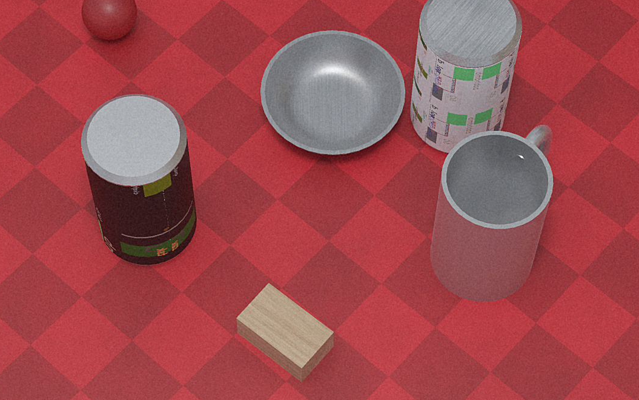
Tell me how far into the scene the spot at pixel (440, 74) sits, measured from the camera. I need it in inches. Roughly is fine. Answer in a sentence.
It's roughly 44 inches from the lens.
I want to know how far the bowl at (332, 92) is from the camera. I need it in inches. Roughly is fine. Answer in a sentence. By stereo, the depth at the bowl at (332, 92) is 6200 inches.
Roughly 49 inches. The 6200 inches figure must have the wrong number or unit.
